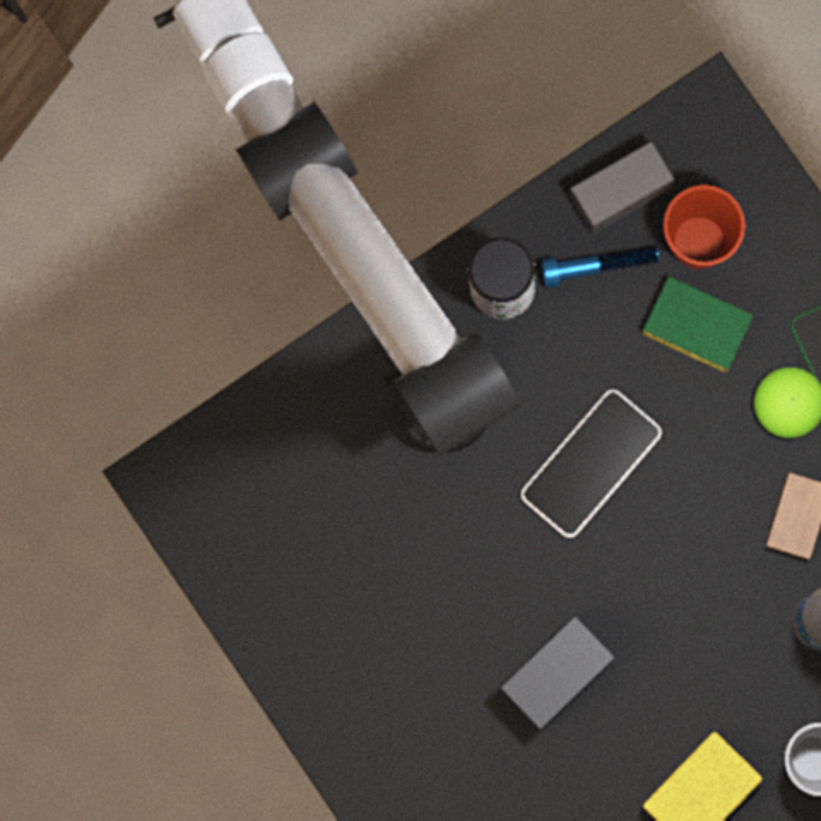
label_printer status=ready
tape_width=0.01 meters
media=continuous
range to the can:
2.89 meters.
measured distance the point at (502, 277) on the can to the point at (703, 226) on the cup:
0.25 meters.
